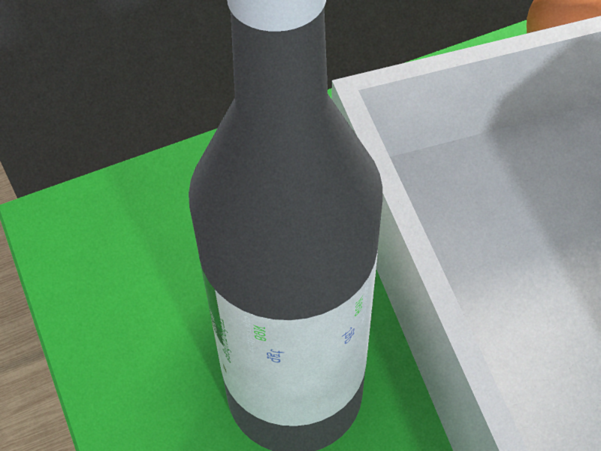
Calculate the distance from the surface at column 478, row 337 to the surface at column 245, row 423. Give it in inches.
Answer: Close to 5.7 inches.
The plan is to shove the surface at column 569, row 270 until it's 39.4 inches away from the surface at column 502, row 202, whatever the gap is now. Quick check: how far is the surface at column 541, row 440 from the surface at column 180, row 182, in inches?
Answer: ~10.7 inches
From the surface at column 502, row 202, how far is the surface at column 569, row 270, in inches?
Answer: roughly 2.4 inches
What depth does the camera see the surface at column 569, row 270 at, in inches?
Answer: About 21.5 inches.
